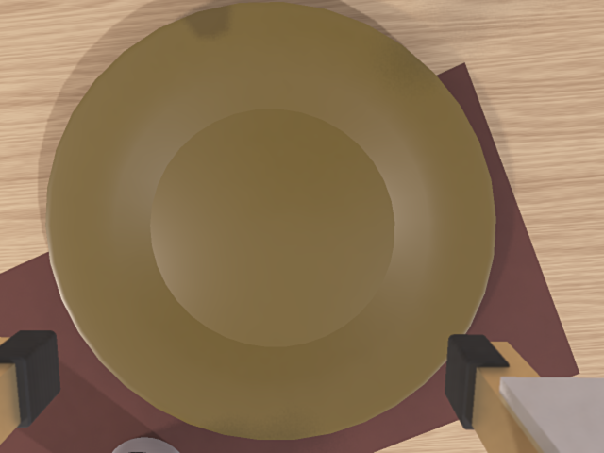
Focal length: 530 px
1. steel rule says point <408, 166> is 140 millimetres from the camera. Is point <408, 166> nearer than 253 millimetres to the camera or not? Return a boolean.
True
